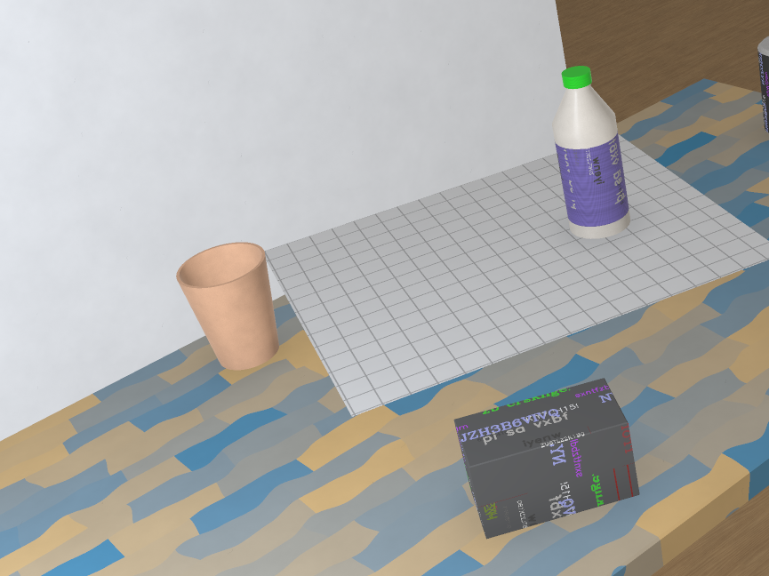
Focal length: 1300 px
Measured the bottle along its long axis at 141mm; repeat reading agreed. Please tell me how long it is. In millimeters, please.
141

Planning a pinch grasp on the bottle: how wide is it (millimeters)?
49

